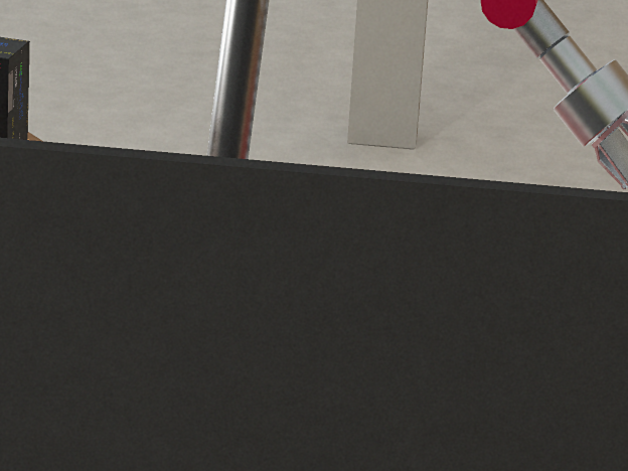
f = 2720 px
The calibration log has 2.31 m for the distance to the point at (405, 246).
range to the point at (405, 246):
2.31 m.
